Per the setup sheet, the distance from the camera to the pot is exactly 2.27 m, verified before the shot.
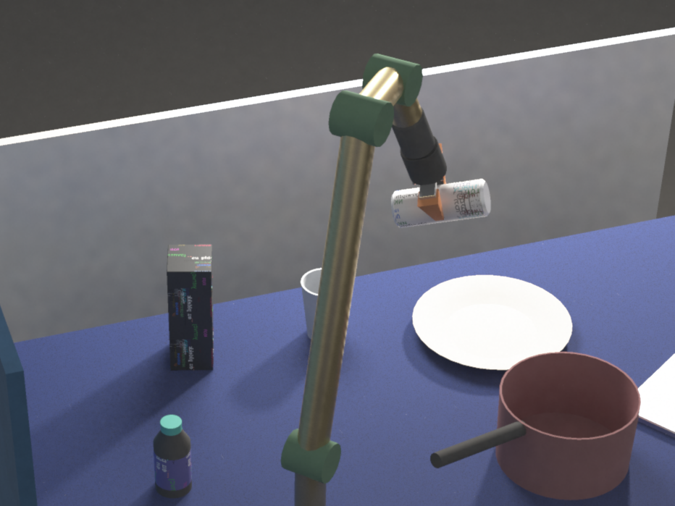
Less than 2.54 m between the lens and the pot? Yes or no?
yes
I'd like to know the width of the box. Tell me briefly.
0.06 m
